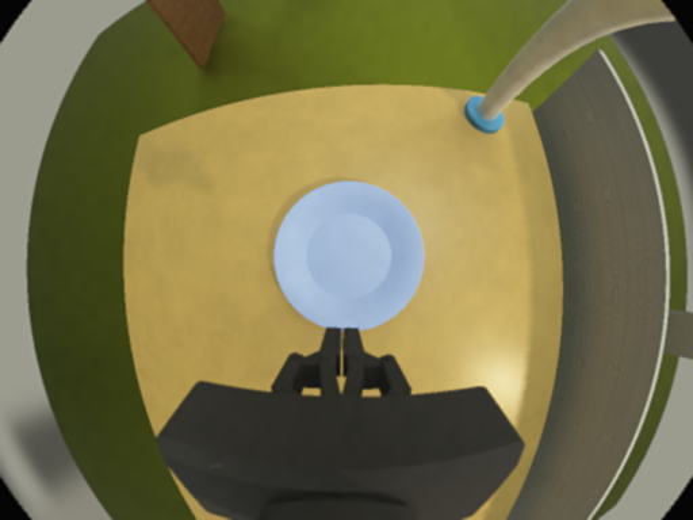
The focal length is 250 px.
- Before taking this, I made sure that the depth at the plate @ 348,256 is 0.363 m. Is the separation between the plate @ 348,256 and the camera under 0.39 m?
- Yes.
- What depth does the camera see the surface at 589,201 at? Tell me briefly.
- It's 0.297 m away.
